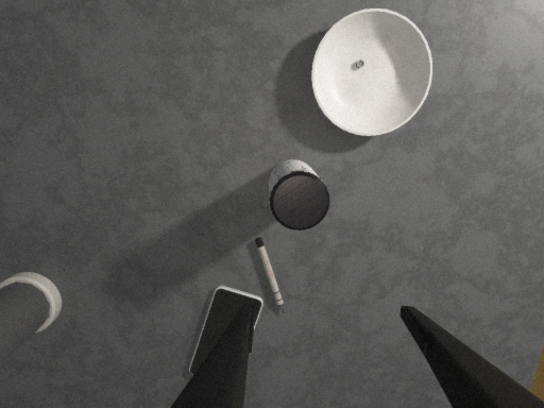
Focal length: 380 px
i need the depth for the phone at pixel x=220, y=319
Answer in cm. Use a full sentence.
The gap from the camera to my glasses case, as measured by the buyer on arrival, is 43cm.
The phone at pixel x=220, y=319 sits 57cm from the camera.
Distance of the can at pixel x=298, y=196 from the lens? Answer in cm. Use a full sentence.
Along the camera's viewing axis, the can at pixel x=298, y=196 is 41cm out.
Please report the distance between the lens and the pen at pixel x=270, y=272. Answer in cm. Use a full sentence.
The distance between the lens and the pen at pixel x=270, y=272 is 55cm.
